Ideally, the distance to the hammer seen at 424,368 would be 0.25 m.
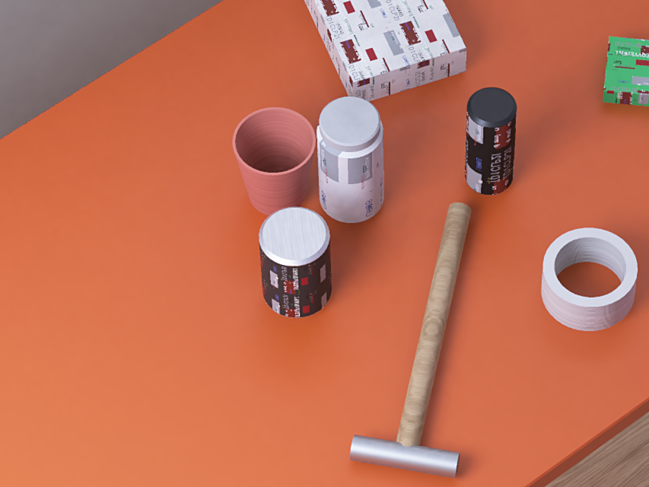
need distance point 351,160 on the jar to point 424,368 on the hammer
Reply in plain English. About 0.23 m.
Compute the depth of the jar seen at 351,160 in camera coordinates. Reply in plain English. 3.2 m, roughly.
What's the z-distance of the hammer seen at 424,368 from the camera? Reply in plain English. Depth: 3.18 m.
